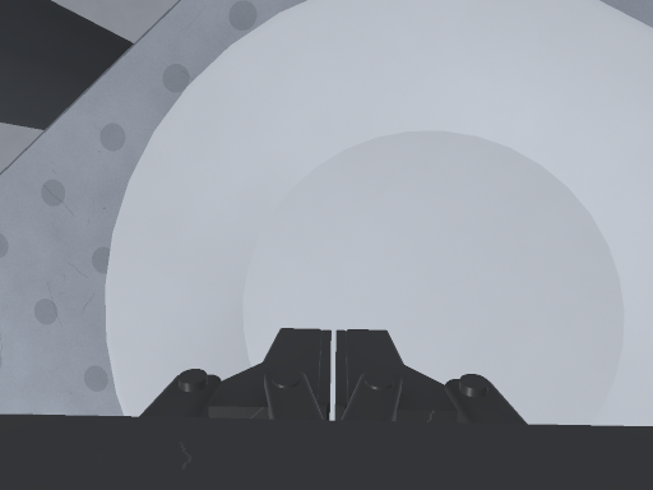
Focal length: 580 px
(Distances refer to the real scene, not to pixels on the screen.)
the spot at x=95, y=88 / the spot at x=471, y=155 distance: 6.4 inches
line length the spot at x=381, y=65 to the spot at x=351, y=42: 0.6 inches
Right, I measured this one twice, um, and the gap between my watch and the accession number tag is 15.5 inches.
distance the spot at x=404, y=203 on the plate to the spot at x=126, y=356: 5.1 inches
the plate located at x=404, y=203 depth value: 9 inches
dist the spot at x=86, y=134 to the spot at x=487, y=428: 9.4 inches
